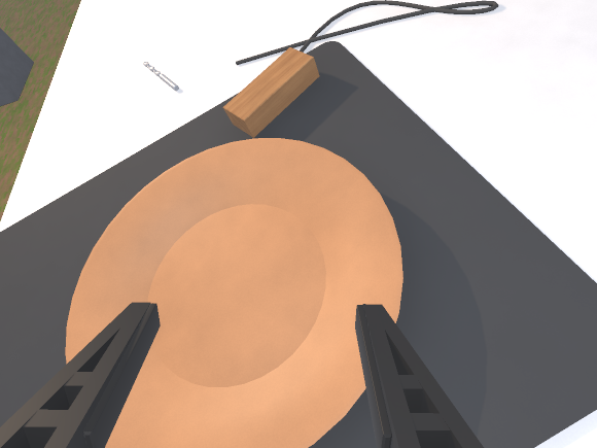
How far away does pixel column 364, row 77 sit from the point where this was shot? About 33 centimetres
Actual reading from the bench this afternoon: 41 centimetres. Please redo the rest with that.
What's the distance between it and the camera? 41 centimetres
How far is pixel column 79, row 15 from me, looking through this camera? About 67.4 centimetres
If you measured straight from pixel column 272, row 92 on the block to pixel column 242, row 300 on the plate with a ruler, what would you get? About 19.9 centimetres
